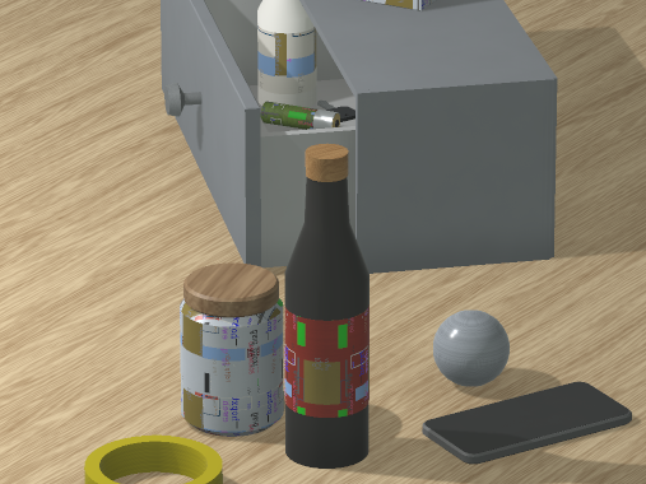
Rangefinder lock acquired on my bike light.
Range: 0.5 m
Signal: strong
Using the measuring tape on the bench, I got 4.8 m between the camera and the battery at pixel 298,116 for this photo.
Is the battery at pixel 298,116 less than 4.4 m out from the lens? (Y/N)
N

